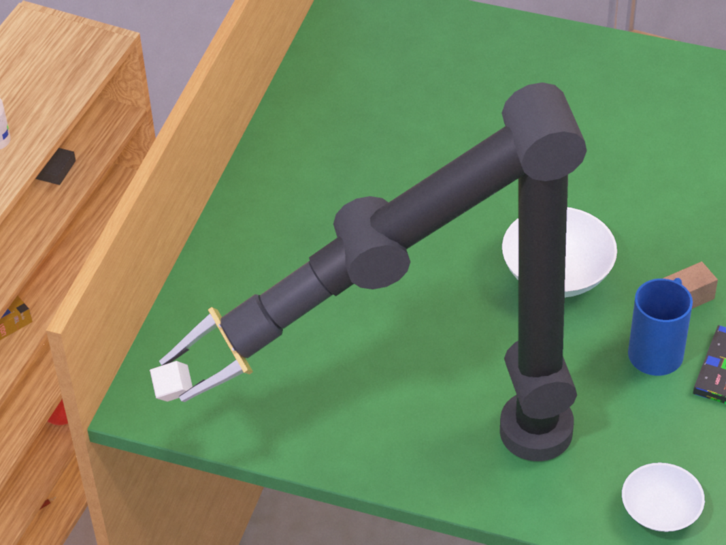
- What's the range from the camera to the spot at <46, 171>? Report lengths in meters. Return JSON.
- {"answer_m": 3.06}
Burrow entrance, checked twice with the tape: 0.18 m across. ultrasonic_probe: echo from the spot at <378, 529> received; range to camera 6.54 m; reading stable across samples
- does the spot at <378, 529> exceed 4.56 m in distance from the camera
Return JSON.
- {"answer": true}
